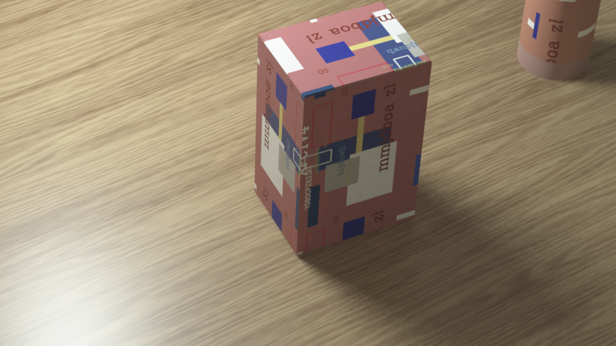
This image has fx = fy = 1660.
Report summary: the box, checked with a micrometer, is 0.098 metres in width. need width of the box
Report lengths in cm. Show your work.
Physical span ≈ 9.8 cm (as stated)
So the width is 9.8 cm.
